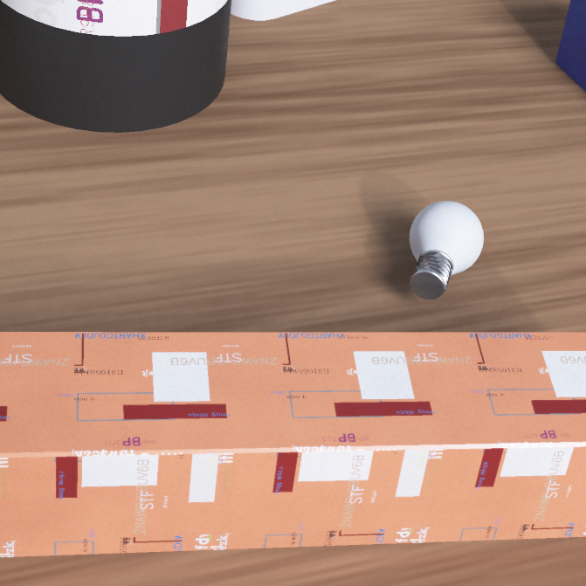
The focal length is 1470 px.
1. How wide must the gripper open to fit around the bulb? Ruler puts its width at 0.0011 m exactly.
That 0.0011 m doesn't fit this picture. I'd estimate 0.023 m.
